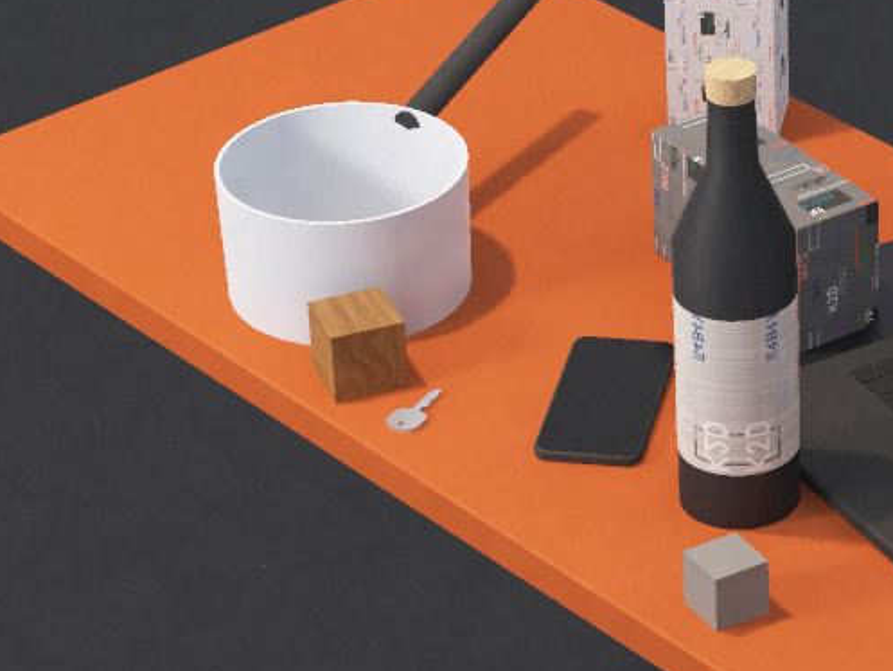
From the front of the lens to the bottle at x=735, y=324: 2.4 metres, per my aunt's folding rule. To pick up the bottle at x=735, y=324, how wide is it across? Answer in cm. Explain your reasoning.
Depth = 240.0 cm (given)
Endpoints: (672, 295), (796, 293)
Size in pixels = √((796 − 672)² + (295 − 293)²) = 124 px
Focal length ≈ 4260 px
Real size = depth × size in pixels / focal length = 240.0 × 124 / 4260 = 7.0 cm
